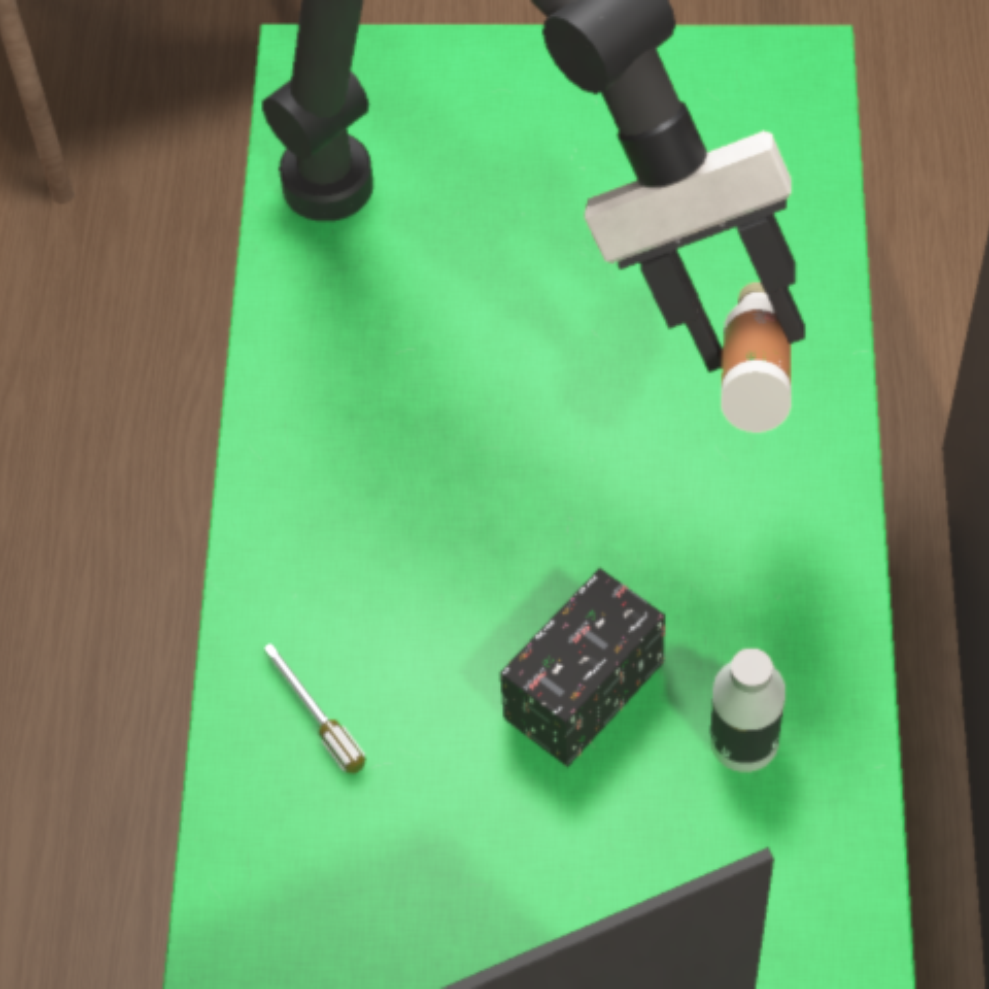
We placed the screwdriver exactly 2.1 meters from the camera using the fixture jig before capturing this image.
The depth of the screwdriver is 2.1 meters.
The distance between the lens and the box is 2.1 meters.
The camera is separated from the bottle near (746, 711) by 2 meters.
